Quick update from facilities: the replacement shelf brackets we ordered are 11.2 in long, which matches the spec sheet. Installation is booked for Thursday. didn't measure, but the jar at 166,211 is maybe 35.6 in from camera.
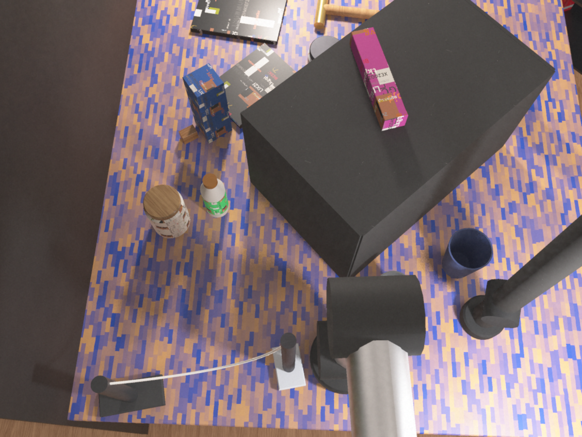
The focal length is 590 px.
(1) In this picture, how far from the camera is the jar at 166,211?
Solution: around 47.5 in
